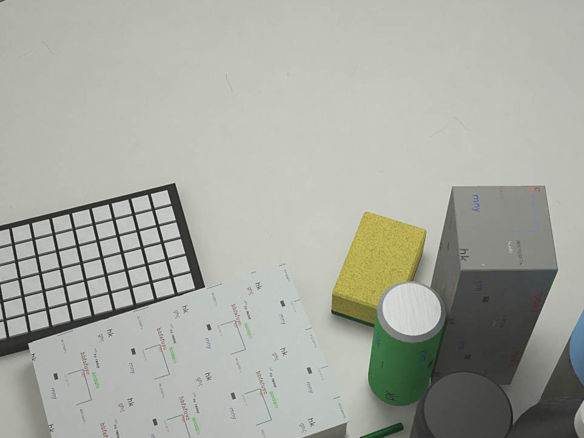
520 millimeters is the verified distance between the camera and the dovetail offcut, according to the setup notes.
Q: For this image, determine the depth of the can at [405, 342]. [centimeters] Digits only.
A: 81.4
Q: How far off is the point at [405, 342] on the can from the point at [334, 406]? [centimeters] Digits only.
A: 10.8
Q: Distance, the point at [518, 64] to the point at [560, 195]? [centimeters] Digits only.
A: 16.7
